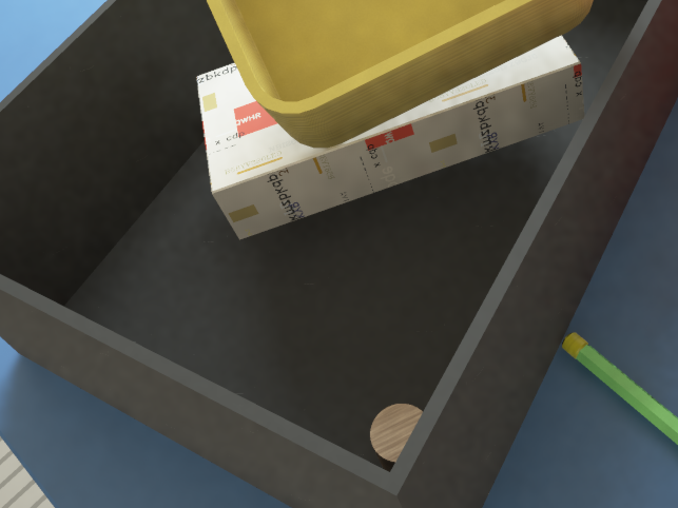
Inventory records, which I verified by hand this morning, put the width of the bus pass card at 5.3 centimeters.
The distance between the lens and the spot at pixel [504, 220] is 42.8 centimeters.
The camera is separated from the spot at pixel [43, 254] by 43.4 centimeters.
